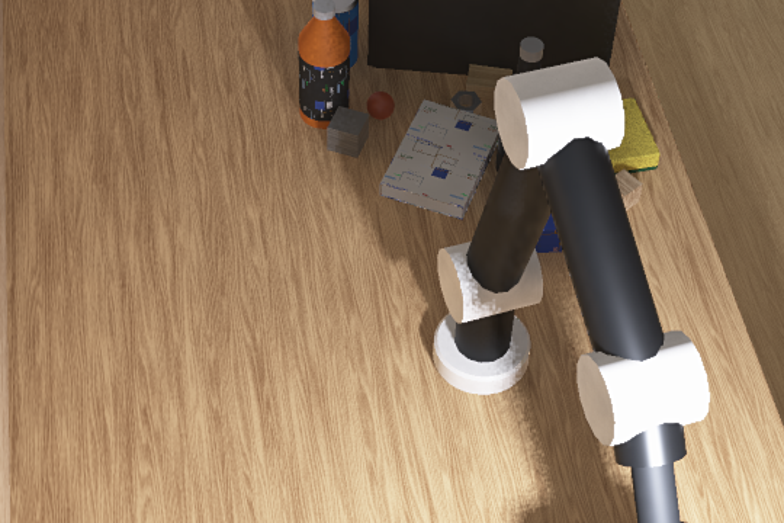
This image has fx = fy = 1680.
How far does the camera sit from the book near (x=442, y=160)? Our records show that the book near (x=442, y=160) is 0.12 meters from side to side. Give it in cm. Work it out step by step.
Physical size ≈ 12.0 cm (as stated)
Edge pixels: (403, 141), (480, 177)
Size in the image = √((480 - 403)² + (177 - 141)²) = 85 px
Depth = focal length × physical size / size in the image = 1680 × 12.0 / 85 = 237.2 cm
